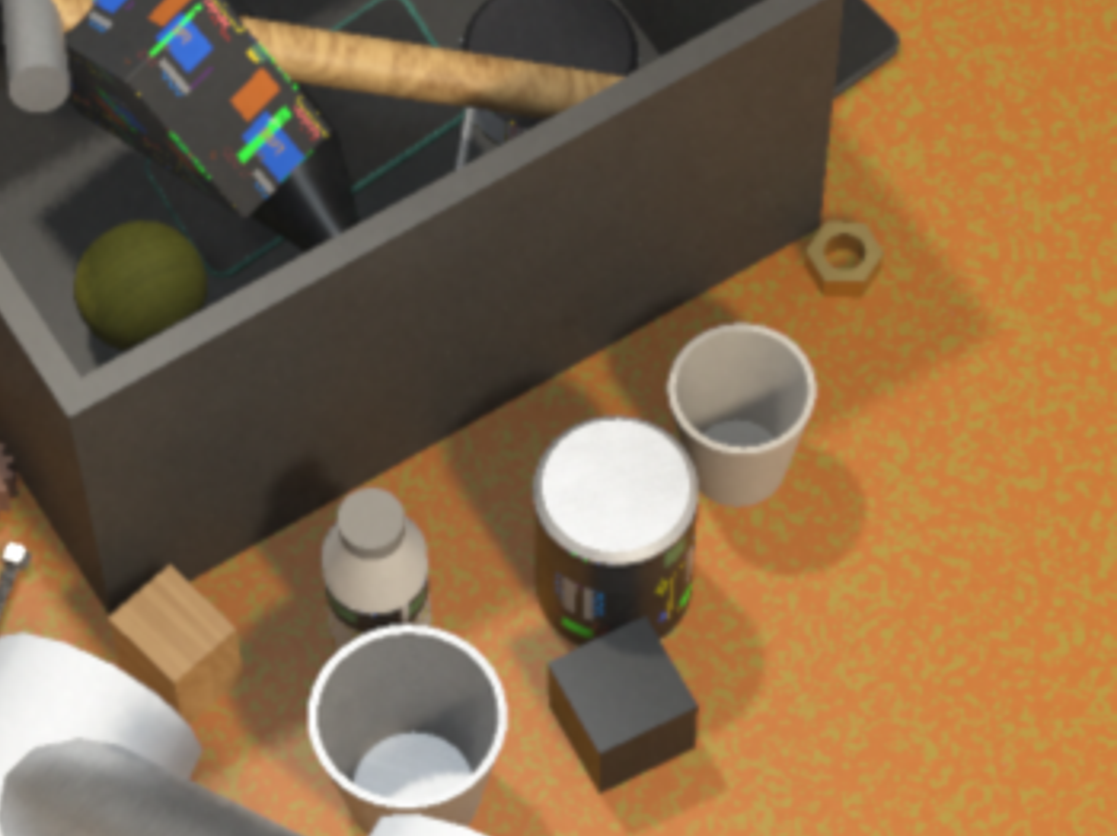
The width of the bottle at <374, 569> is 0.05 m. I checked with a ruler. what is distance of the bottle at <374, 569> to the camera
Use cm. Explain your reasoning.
Physical span = 5.0 cm, as given
Endpoints: (323, 574), (425, 562)
Span in pixels = √((425 - 323)² + (574 - 562)²) = 103 px
Focal length ≈ 4600 px
Depth = focal length · physical span / span in pixels = 4600 · 5.0 / 103 = 223.3 cm
